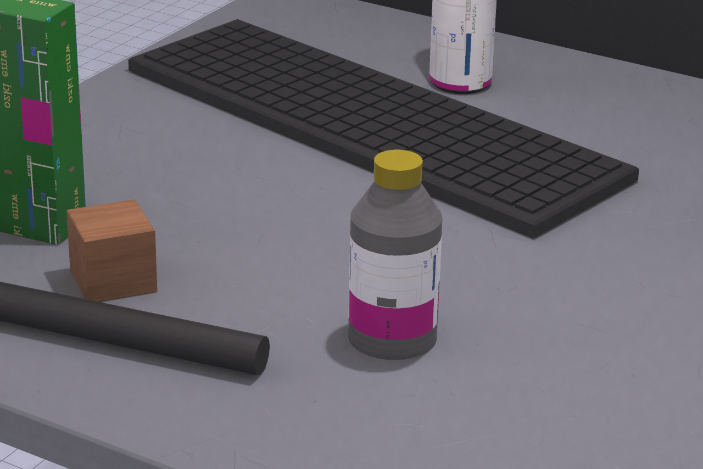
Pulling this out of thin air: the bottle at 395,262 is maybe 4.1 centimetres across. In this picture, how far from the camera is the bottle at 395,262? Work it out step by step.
True size ≈ 5.7 cm
Endpoints: (350, 253), (440, 256)
Size in the image = √((440 − 350)² + (256 − 253)²) = 90 px
Focal length ≈ 1860 px
Depth = focal length × true size ÷ size in the image = 1860 × 5.7 ÷ 90 = 117.8 cm
